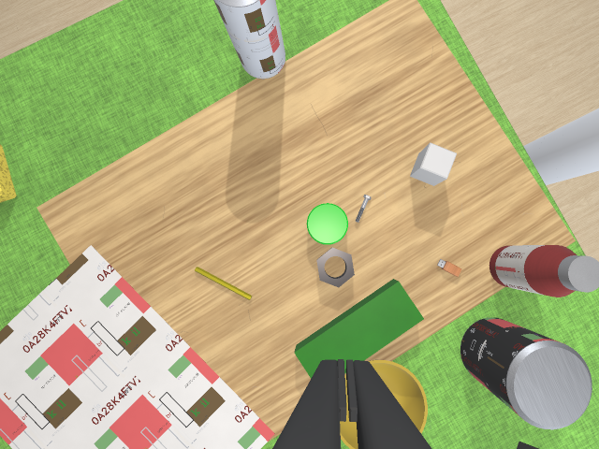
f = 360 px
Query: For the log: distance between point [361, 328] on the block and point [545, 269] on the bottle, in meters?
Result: 0.183
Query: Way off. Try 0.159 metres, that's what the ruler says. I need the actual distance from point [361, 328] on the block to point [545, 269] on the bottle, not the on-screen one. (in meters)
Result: 0.159
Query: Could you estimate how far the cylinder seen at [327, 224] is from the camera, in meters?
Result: 0.336
